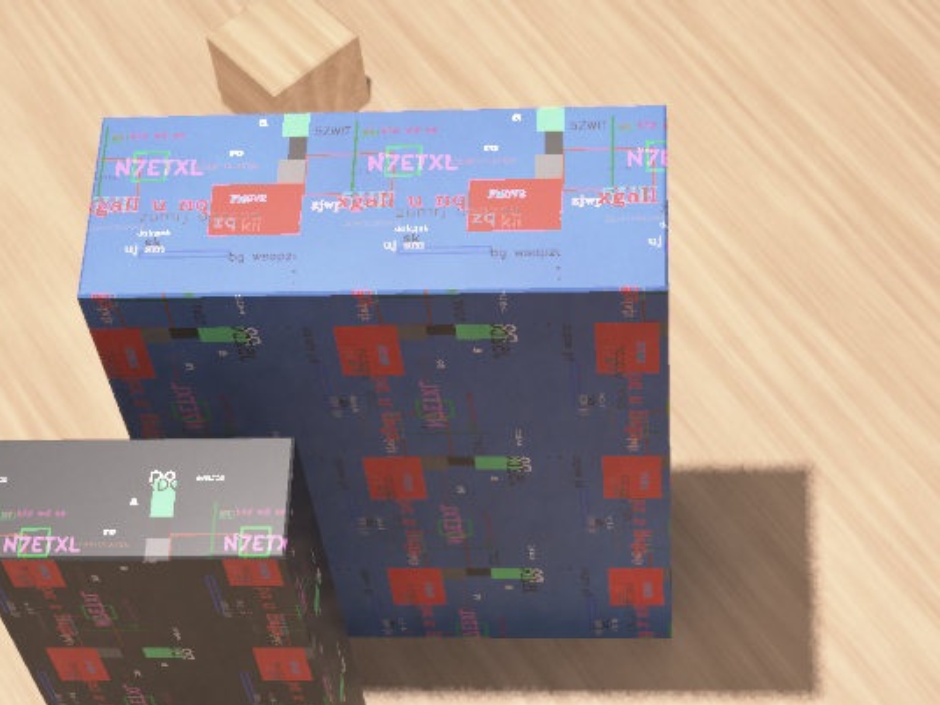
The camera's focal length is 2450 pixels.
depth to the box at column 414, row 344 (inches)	25.8
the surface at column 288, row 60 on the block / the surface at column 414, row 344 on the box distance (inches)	10.4
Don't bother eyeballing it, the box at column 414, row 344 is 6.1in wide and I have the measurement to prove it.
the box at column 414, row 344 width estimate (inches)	6.1
